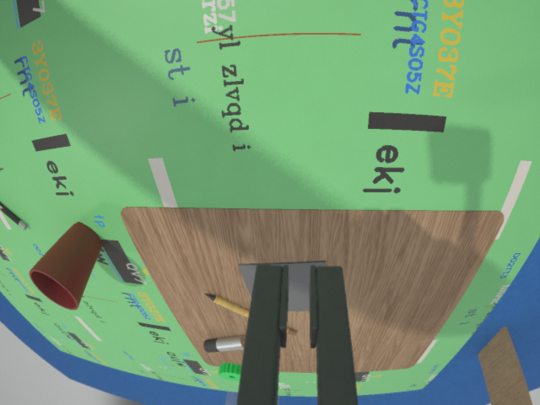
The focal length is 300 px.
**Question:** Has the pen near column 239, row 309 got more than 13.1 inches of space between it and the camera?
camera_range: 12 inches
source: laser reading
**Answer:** No.

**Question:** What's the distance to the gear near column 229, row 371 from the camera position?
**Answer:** 16.2 inches.

